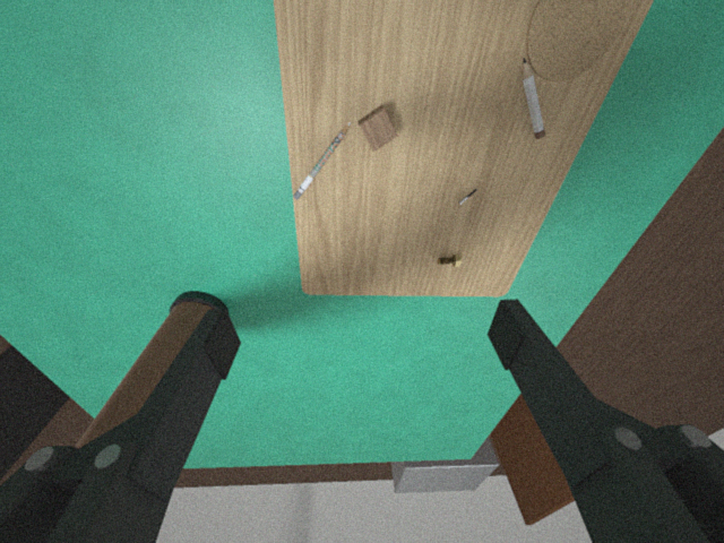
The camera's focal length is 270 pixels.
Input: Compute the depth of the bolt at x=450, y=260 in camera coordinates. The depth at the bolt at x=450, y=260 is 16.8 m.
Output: It looks closer to 16.8 in, so I'd double-check that 16.8 m.
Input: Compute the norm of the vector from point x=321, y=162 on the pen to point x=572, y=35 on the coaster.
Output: 11.4 in
